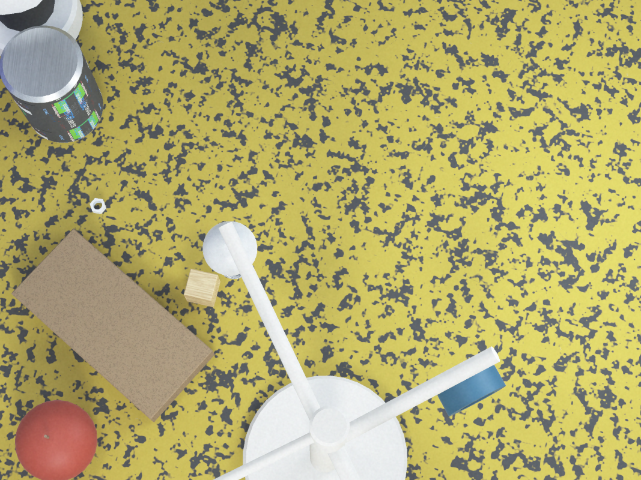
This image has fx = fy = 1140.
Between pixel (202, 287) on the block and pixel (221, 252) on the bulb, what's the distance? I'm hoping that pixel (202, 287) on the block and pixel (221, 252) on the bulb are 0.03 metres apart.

0.156 metres.

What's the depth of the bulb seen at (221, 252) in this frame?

0.879 metres.

